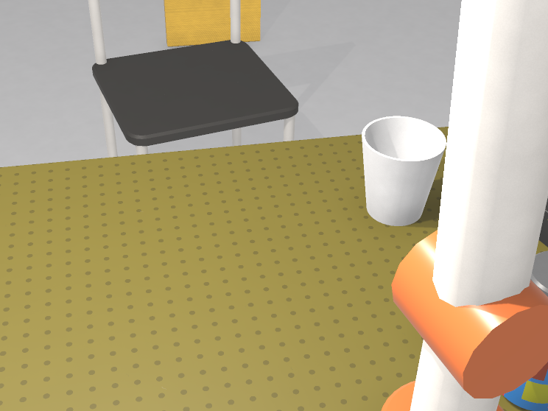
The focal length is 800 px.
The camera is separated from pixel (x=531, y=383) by 0.636m.
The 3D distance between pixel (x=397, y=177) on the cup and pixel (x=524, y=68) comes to 0.426m.
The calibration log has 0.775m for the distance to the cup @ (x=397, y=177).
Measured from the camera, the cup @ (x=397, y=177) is 0.775m away.
